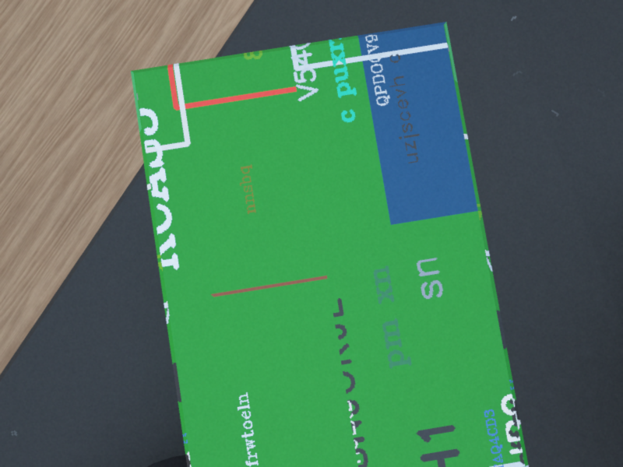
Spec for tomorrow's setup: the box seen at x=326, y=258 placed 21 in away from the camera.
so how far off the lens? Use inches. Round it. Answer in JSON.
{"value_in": 7}
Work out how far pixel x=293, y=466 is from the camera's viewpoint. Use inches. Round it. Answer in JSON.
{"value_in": 7}
